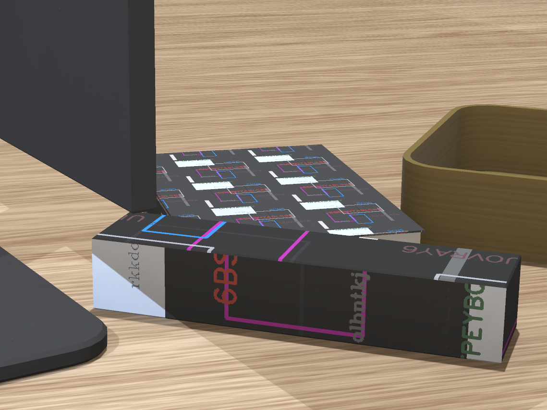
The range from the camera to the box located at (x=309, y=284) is 64 cm.
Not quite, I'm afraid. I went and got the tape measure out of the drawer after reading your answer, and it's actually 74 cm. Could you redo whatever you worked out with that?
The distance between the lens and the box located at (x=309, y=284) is 74 cm.
